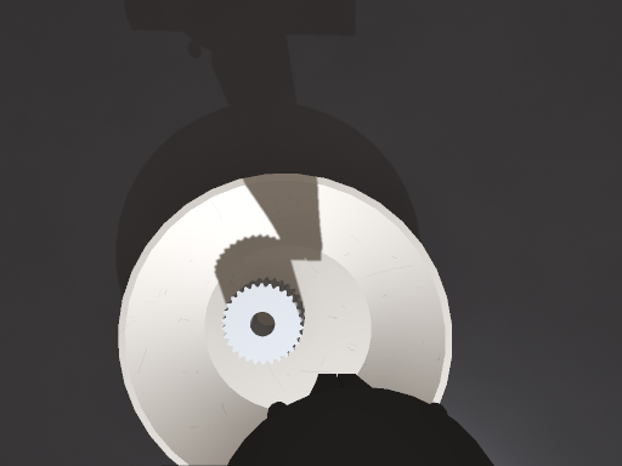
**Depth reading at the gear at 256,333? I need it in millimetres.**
175 millimeters

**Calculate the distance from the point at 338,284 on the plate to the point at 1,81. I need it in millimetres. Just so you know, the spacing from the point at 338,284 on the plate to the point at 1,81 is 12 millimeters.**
12 millimeters can't be right. It looks like about 189 millimeters.

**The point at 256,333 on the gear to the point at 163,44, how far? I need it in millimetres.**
143 millimeters

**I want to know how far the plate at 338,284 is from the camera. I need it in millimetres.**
190 millimeters

